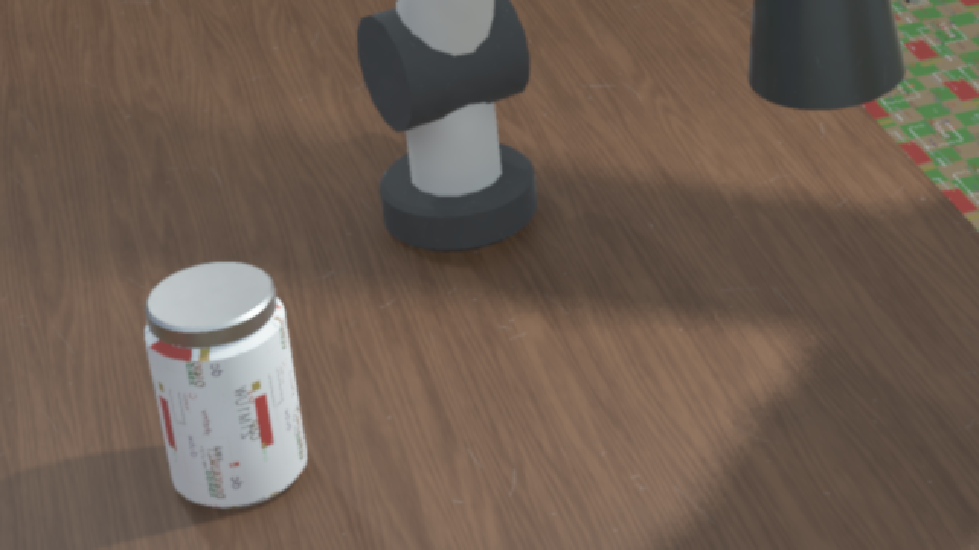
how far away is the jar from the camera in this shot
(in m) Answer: 1.257 m
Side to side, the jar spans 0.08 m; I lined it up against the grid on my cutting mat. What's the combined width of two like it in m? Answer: 0.16 m
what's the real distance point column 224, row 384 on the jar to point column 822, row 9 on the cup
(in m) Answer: 0.453 m
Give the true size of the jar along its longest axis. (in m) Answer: 0.146 m
